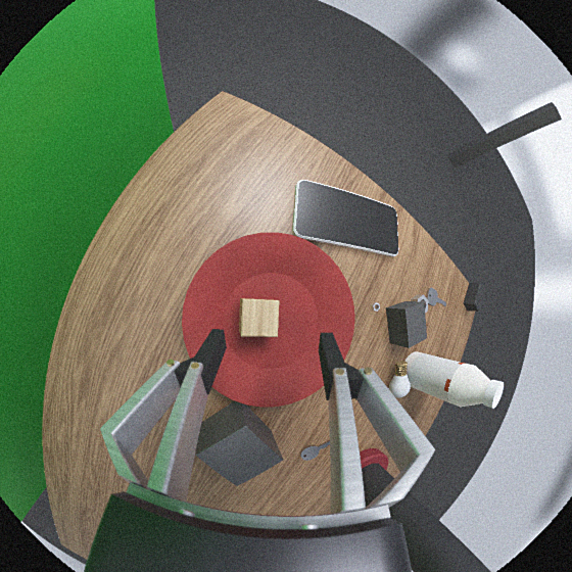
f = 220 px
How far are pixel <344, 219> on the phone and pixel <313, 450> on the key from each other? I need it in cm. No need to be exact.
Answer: roughly 29 cm
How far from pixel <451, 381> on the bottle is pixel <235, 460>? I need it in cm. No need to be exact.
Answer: Straight line: 24 cm.
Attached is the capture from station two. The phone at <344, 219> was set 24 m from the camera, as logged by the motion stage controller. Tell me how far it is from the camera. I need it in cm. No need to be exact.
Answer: That 24 m doesn't fit this picture. I'd estimate 24 cm.
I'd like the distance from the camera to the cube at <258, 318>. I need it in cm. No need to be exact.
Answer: 18 cm.
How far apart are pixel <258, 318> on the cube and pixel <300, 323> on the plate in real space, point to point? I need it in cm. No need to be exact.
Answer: Roughly 6 cm in a straight line.
